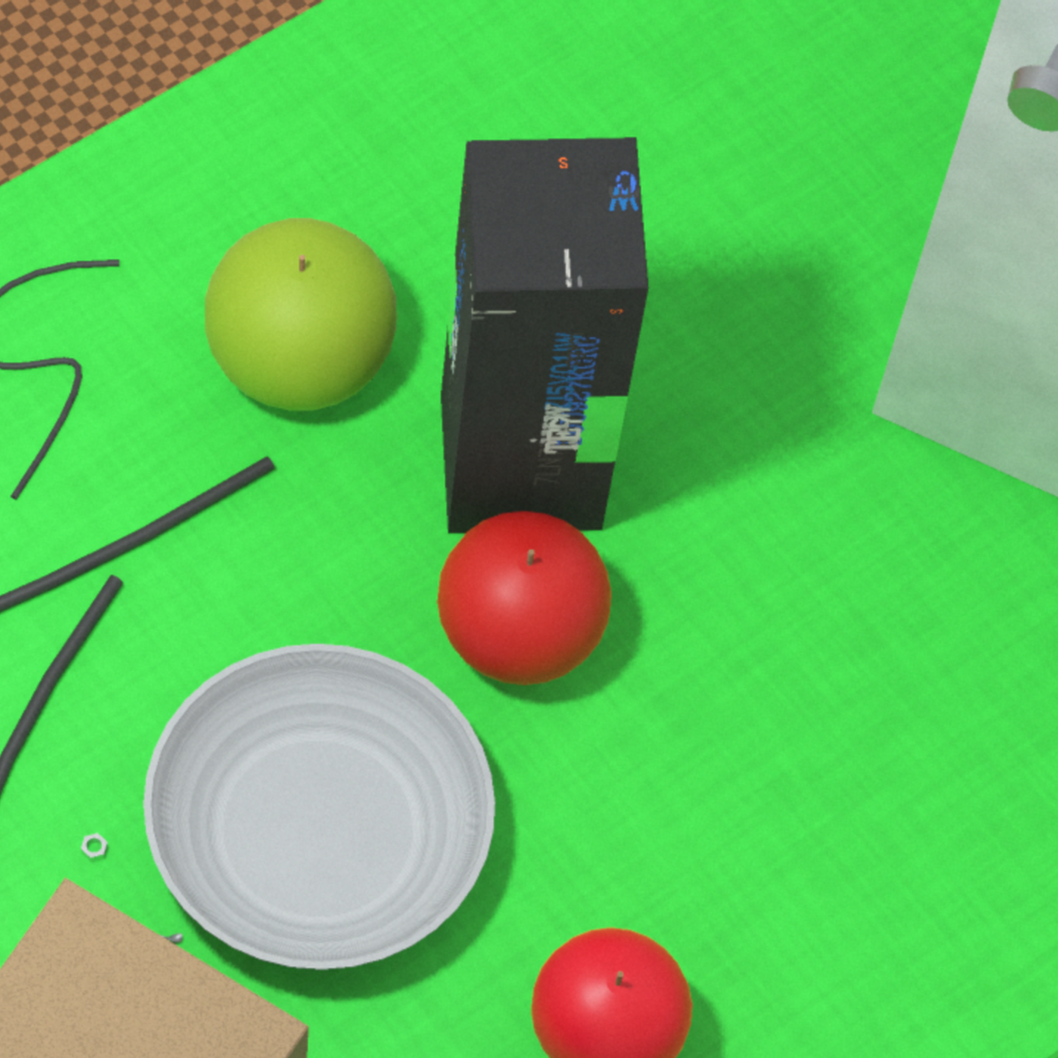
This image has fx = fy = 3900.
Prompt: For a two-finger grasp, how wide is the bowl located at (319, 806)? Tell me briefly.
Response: Approximately 0.5 feet.

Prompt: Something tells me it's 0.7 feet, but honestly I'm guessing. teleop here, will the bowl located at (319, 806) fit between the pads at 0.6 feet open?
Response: Yes

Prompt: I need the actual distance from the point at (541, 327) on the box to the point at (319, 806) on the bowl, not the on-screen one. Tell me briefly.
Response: Just about 0.8 feet.

